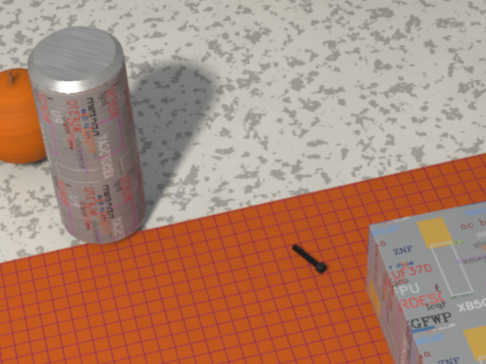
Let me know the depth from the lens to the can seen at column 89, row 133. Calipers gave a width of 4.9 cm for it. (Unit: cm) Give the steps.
Actual span: about 4.9 cm, as given
Edge pixels: (44, 144), (134, 126)
Apparent span = sqrt((134 - 44)^2 + (144 - 126)^2) = 92 px
Focal length: about 1310 px
Distance = focal length * actual span / apparent span = 1310 * 4.9 / 92 = 69.8 cm
